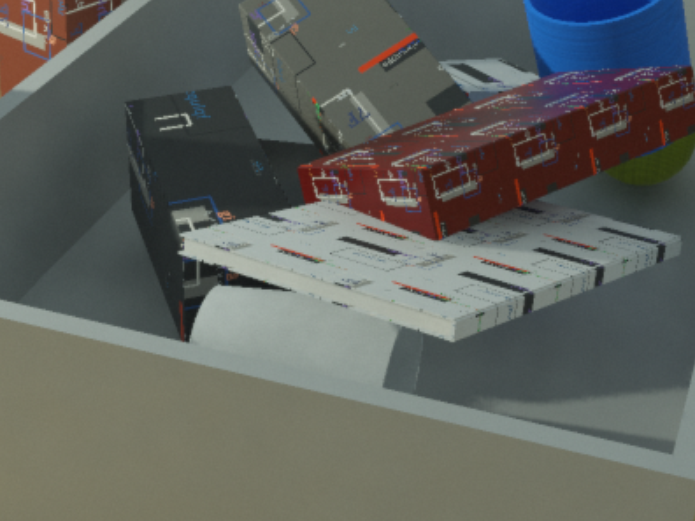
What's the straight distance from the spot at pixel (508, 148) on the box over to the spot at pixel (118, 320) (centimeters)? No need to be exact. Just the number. 25
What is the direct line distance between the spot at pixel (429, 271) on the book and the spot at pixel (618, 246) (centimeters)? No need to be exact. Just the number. 12
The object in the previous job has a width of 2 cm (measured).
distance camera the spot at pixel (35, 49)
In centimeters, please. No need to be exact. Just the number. 105
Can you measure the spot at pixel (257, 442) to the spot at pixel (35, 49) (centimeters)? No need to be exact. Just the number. 48
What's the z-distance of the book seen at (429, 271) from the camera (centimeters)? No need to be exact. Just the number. 70
